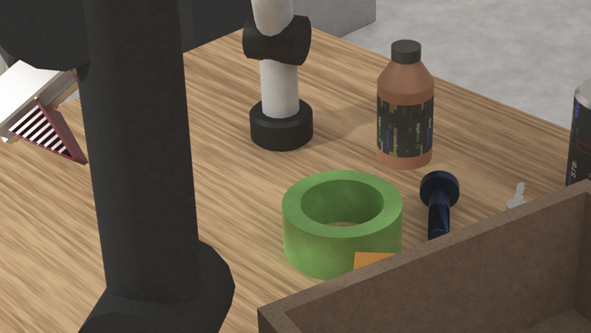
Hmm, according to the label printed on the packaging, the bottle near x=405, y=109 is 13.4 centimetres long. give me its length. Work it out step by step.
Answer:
Physical size: about 13.4 cm (given)
No estimate is needed, so the answer is 13.4 cm.
